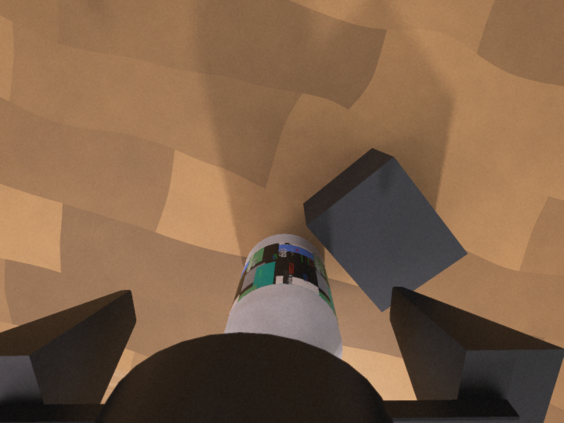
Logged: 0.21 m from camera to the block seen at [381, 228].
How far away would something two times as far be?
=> 0.42 m
